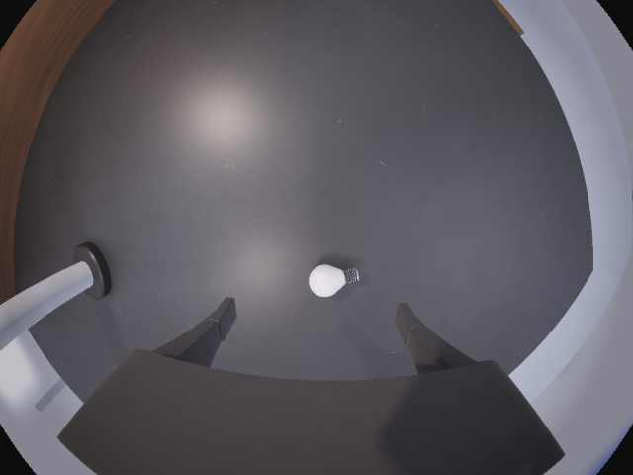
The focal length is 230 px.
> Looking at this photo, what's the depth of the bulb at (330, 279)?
203 millimetres
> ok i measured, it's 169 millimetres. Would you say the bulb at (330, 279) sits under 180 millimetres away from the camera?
Yes
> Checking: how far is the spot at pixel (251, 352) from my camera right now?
215 millimetres
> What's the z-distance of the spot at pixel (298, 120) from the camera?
163 millimetres
